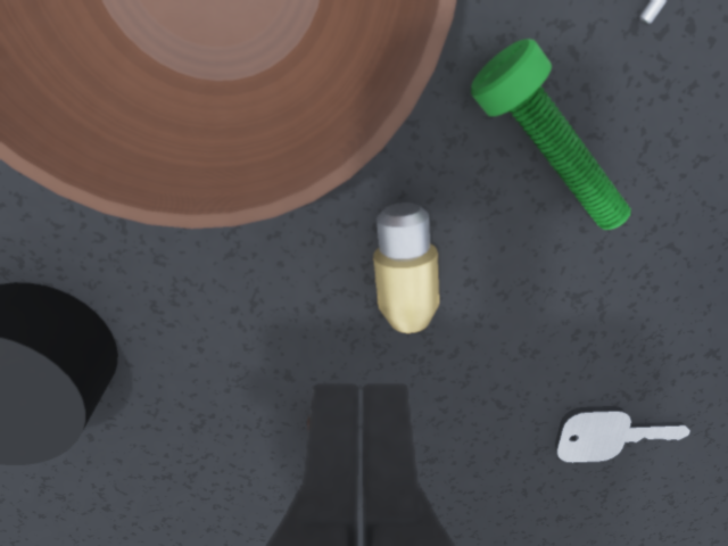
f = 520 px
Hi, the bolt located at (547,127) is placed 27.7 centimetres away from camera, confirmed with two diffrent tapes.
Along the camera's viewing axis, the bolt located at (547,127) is 27.7 centimetres out.
